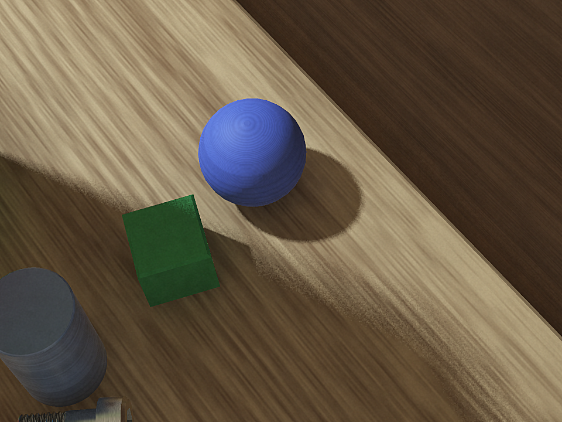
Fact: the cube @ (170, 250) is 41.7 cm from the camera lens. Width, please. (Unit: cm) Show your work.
Depth ≈ 41.7 cm, as given
Edge pixels: (133, 261), (206, 240)
Size in pixels = √((206 - 133)² + (261 - 240)²) = 76 px
Focal length ≈ 1120 px
True size = depth × size in pixels / focal length = 41.7 × 76 / 1120 = 2.8 cm
